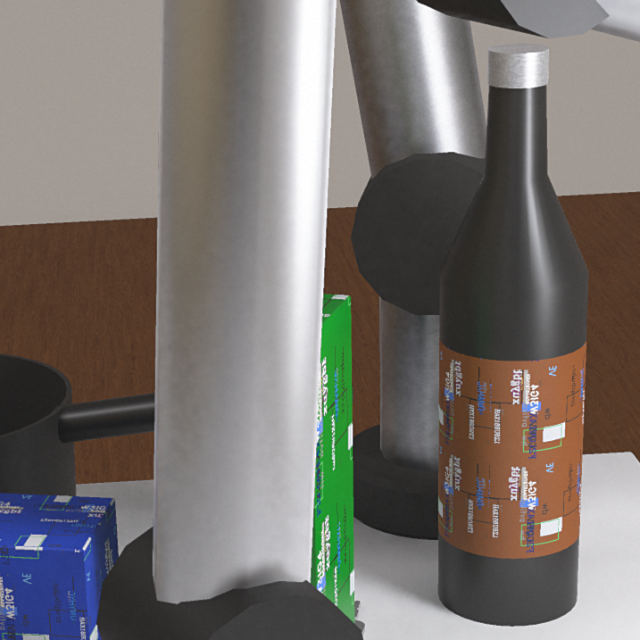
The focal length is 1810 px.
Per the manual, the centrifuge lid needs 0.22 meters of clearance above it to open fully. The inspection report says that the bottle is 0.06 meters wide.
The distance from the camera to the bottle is 0.74 meters.
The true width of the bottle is 0.06 meters.
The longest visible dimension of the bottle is 0.25 meters.
